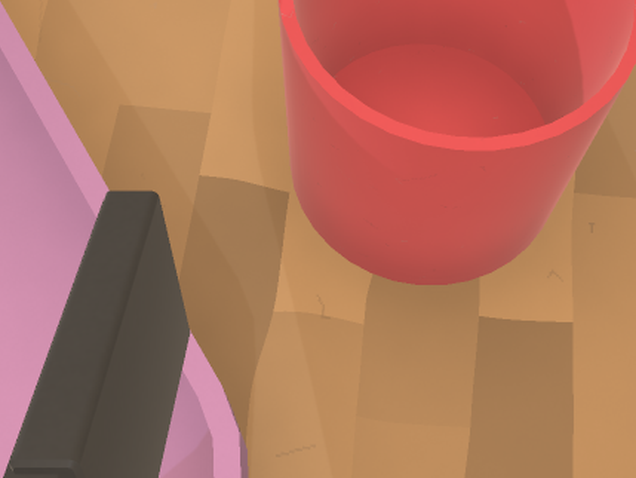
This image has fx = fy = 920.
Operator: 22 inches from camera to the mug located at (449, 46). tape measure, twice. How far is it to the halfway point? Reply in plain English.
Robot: That comes to 11 inches.
